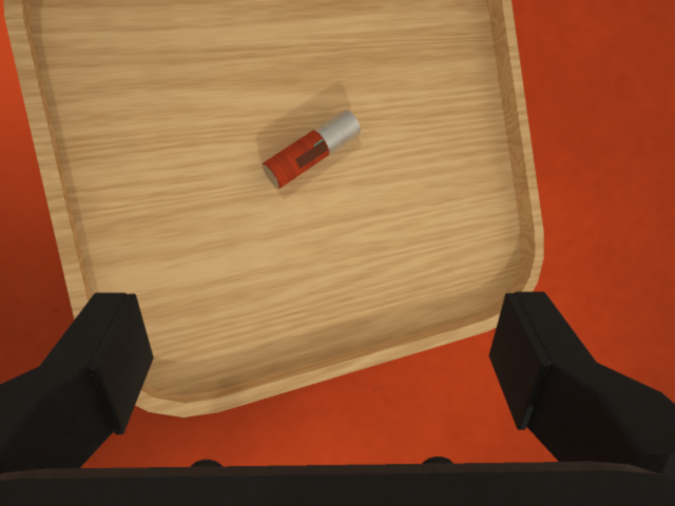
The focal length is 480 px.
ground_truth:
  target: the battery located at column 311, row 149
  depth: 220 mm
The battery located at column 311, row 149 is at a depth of 220 mm.
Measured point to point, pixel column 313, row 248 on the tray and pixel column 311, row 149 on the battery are 48 mm apart.
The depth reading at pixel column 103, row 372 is 98 mm.
